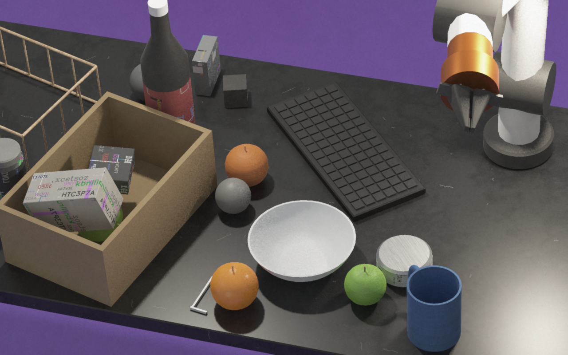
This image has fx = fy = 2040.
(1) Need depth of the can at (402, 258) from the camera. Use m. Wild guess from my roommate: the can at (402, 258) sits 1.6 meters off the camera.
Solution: 3.1 meters
